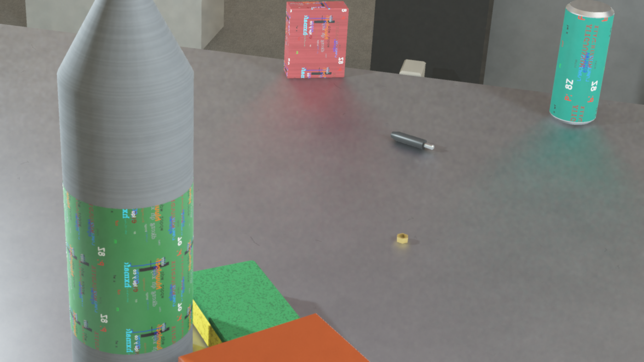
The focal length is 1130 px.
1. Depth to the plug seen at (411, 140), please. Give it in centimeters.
Roughly 120.8 cm.
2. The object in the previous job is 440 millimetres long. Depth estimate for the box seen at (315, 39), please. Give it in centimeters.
Roughly 135.1 cm.
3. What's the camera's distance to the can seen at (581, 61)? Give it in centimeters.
Roughly 125.2 cm.
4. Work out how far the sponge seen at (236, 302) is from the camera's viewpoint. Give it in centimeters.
Roughly 87 cm.
